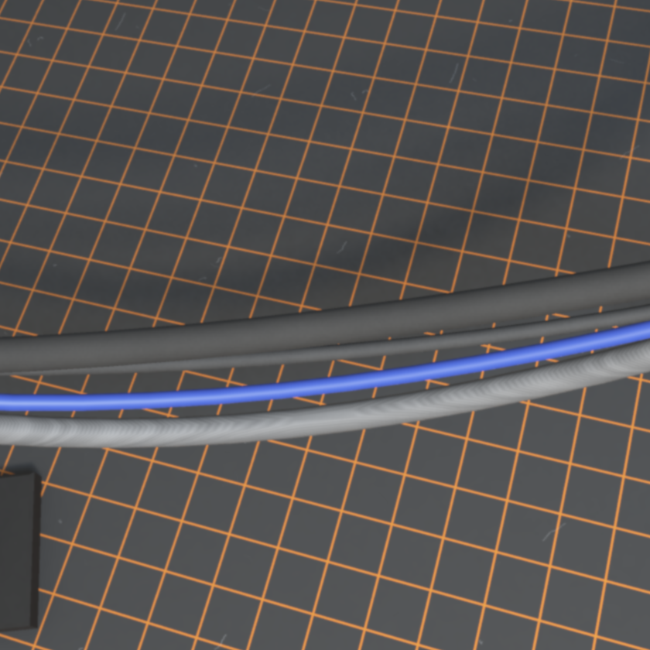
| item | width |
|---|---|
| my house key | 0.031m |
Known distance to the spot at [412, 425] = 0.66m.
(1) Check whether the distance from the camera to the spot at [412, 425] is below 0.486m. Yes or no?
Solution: No
